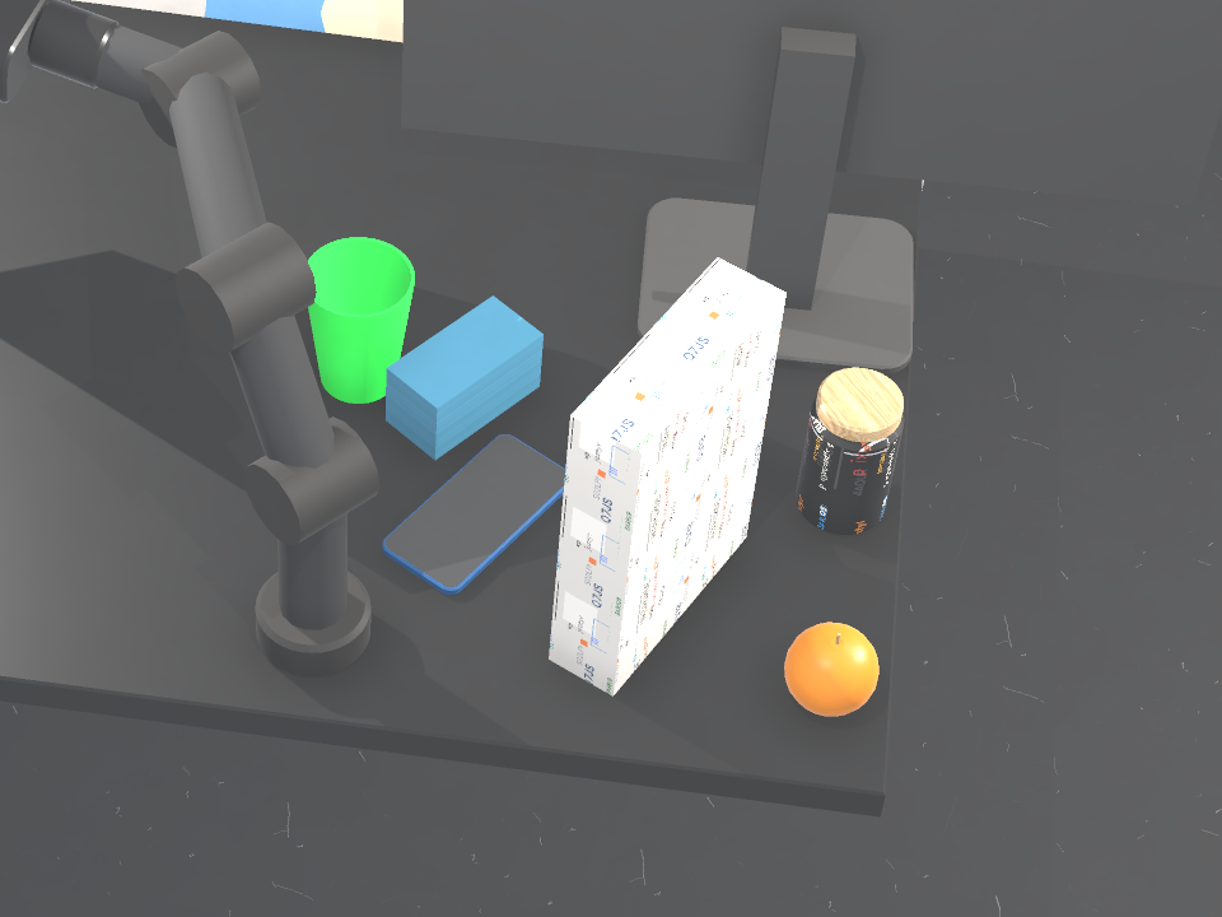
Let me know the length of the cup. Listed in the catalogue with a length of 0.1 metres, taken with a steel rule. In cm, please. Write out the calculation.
Real size = 10.0 cm (as stated)
There's nothing to calculate: the length is 10.0 cm.
